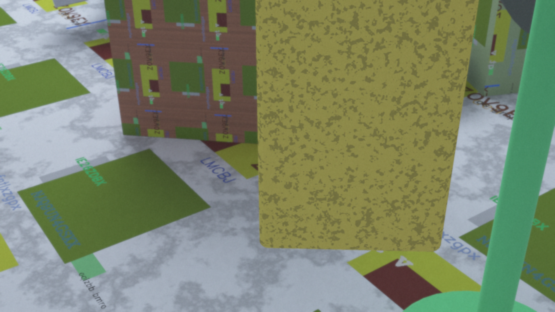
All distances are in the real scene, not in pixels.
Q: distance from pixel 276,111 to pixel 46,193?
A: 19.5 inches.
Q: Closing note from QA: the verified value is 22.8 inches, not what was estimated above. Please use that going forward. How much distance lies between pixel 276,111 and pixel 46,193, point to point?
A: 22.8 inches.
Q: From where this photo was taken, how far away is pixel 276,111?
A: 11.1 inches.
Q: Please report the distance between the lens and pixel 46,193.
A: 31.3 inches.
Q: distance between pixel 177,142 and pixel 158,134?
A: 1.1 inches.
